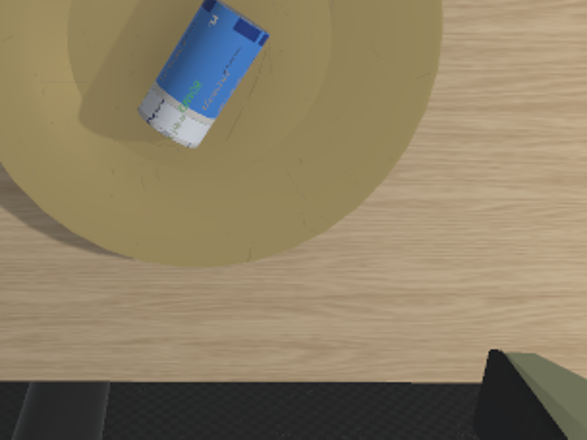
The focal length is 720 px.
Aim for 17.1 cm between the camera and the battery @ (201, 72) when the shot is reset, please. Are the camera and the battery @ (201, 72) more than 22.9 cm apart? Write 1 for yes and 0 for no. 1
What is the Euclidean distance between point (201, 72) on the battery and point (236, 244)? The distance is about 9.4 cm.
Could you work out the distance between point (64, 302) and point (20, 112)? They're about 11 cm apart.
